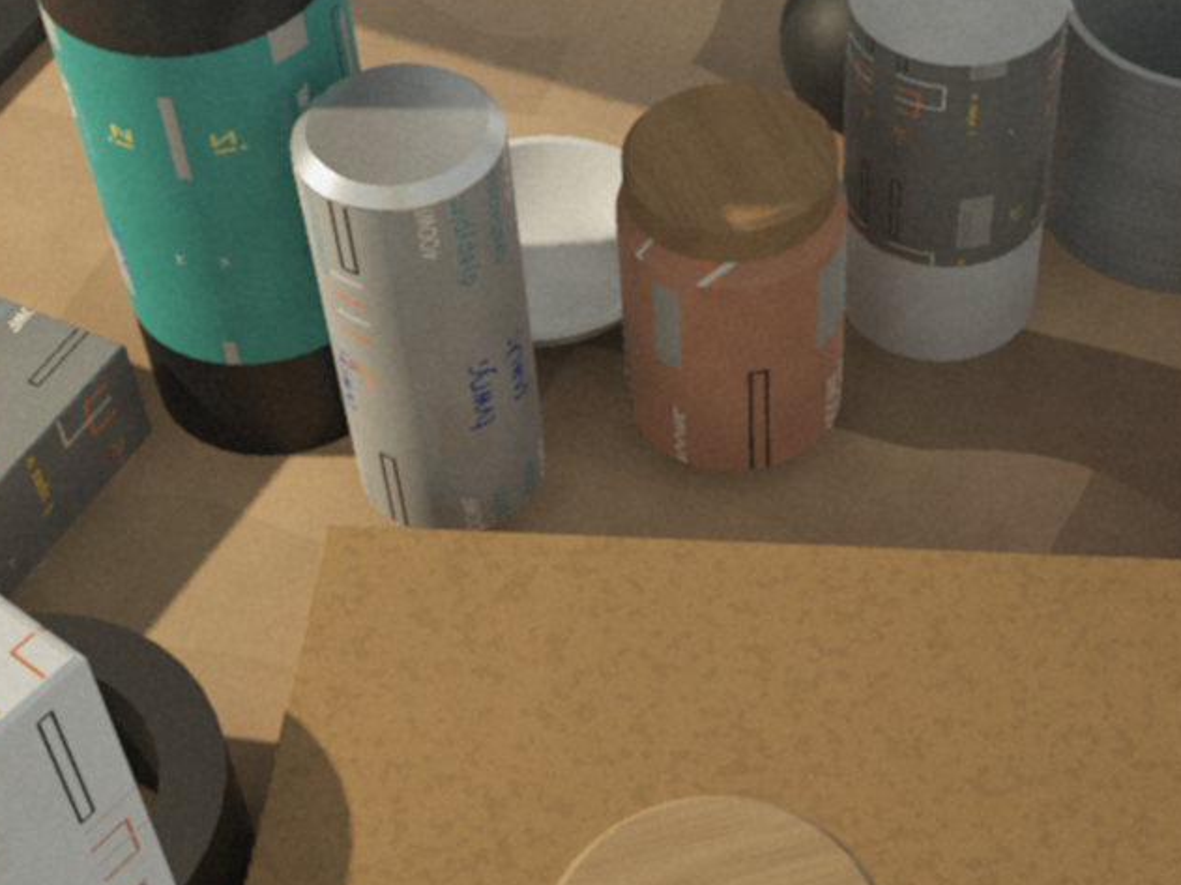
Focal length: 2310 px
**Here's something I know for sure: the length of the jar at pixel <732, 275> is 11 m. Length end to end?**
11 m can't be right. It looks like about 11cm.

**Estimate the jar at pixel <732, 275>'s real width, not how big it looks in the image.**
Roughly 6cm.

